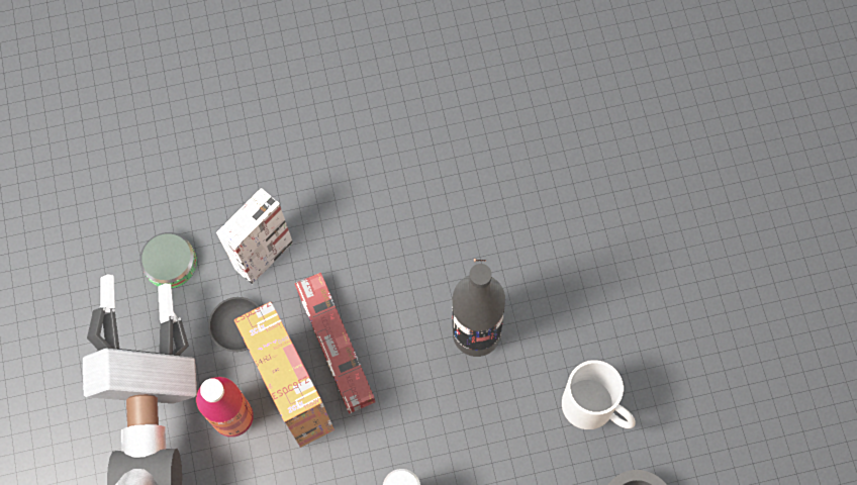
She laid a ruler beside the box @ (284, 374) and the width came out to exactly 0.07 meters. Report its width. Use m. 0.07 meters
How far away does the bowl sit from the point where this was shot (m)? around 2.5 meters
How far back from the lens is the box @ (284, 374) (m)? around 2.22 meters
